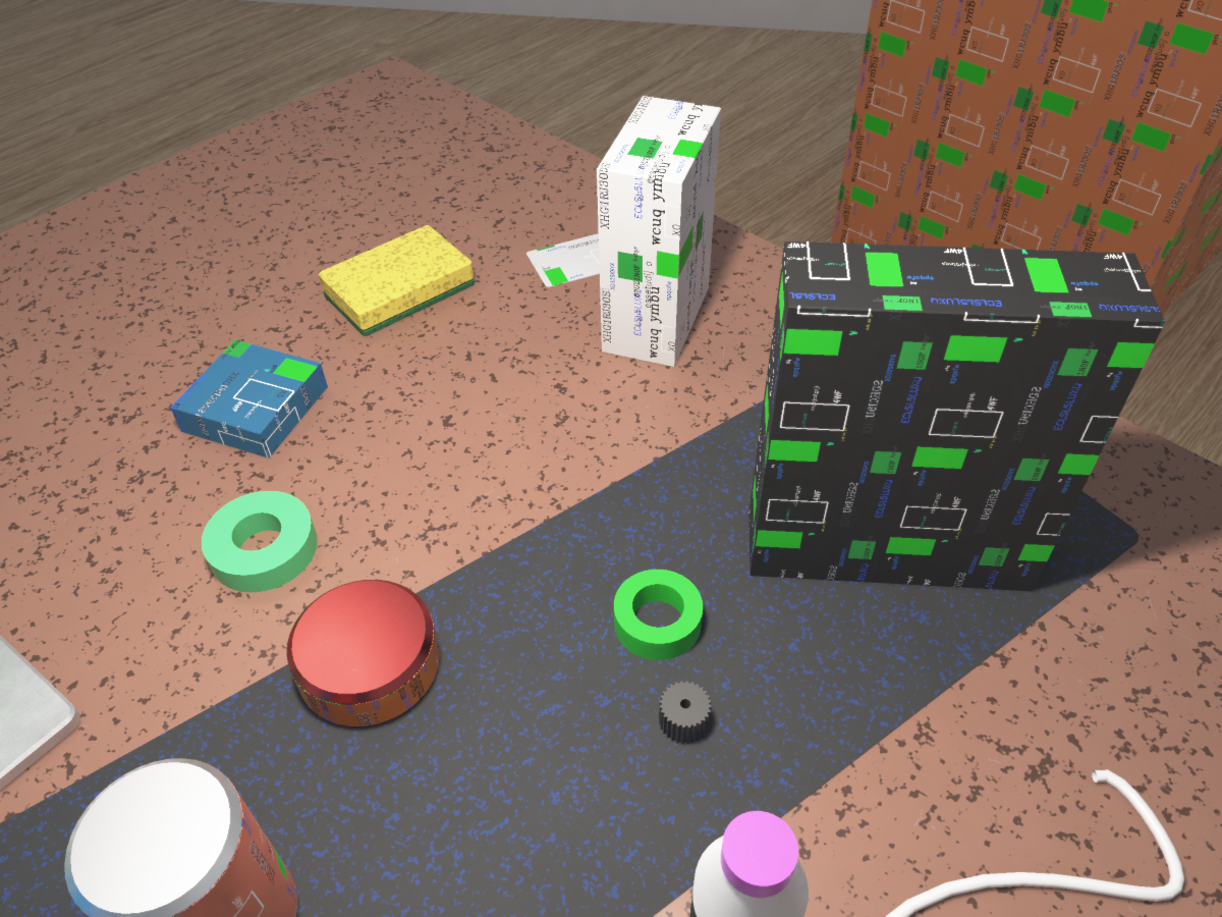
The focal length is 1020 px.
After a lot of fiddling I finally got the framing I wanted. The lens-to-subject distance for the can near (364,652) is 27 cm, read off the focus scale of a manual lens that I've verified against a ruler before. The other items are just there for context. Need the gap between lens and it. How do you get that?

Distance = 27.0 cm, as given
Answer: 27.0 cm
